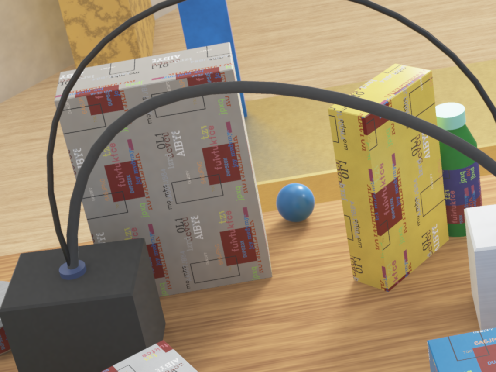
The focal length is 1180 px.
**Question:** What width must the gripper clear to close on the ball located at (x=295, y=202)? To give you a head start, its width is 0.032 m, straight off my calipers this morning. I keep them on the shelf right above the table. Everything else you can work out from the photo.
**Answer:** 0.032 m

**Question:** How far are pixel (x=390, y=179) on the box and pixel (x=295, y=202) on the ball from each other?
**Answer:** 0.14 m

